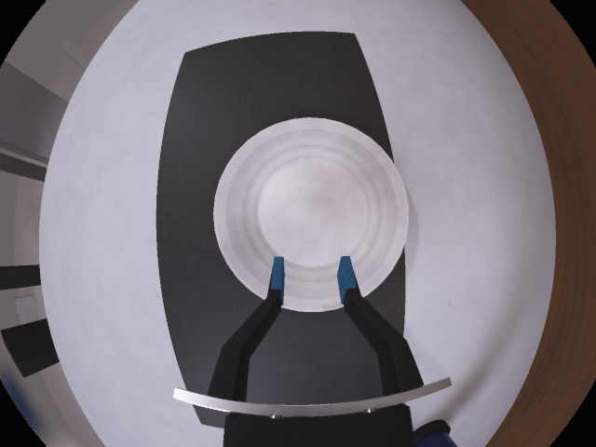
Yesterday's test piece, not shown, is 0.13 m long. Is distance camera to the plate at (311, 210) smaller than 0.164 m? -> No.
